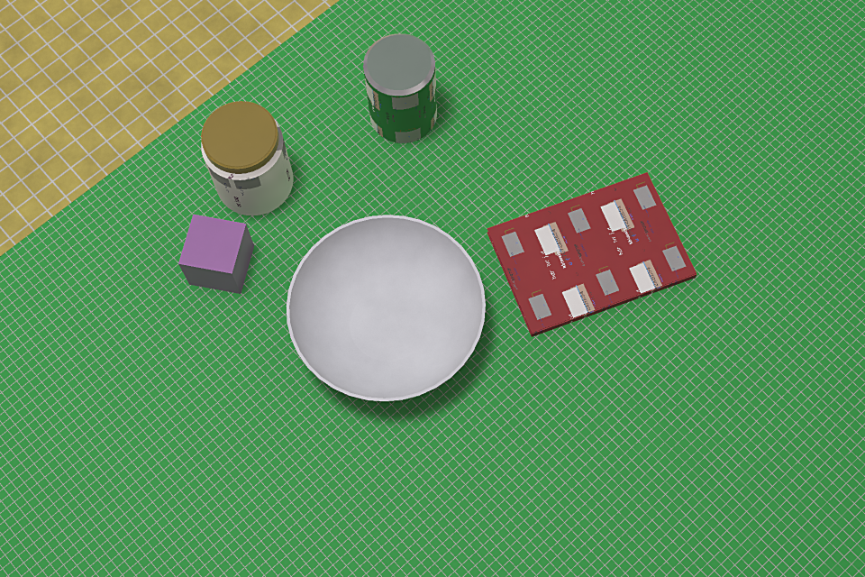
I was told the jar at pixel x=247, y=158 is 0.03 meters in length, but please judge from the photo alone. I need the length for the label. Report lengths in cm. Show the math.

Depth ≈ 132.9 cm
Edge pixels: (226, 104), (269, 211)
Apparent size = √((269 - 226)² + (211 - 104)²) = 115 px
Focal length ≈ 1290 px
Actual size = depth · apparent size / focal length = 132.9 · 115 / 1290 = 11.8 cm
